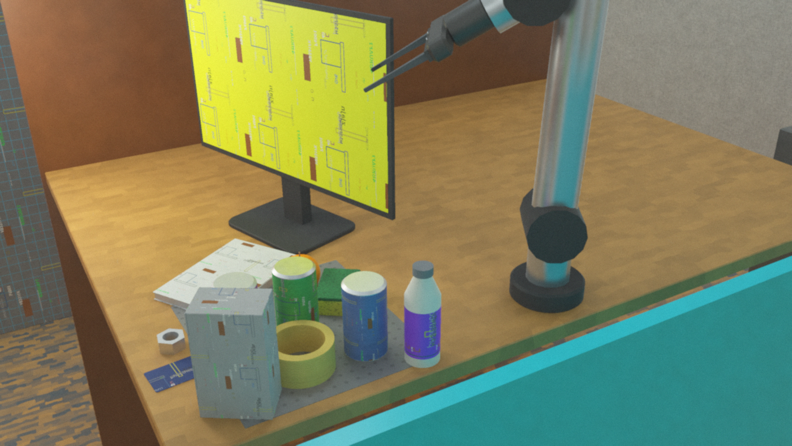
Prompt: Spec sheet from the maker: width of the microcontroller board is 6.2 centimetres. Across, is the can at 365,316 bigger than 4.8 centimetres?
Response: yes

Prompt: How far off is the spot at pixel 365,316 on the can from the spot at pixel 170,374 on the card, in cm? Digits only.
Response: 29.6

